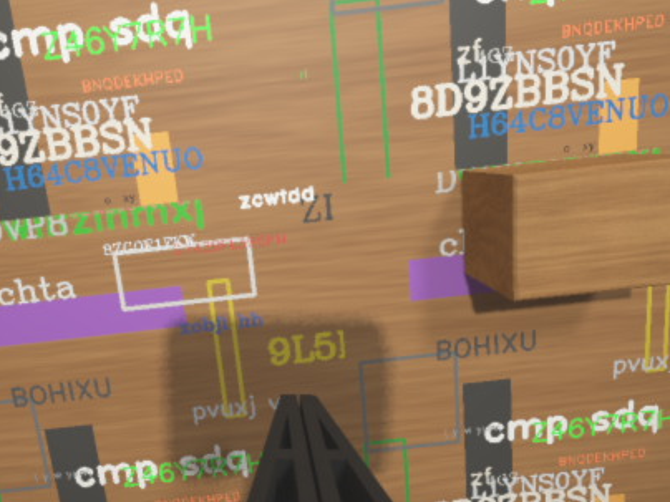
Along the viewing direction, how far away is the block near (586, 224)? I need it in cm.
13.7 cm
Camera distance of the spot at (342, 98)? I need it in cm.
15 cm
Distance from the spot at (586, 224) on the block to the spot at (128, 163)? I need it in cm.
13.4 cm
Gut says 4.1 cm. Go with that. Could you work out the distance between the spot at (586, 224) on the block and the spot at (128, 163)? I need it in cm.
13.4 cm
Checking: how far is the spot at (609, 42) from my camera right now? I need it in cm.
16.1 cm
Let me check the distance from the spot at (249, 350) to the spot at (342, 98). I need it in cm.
9.1 cm
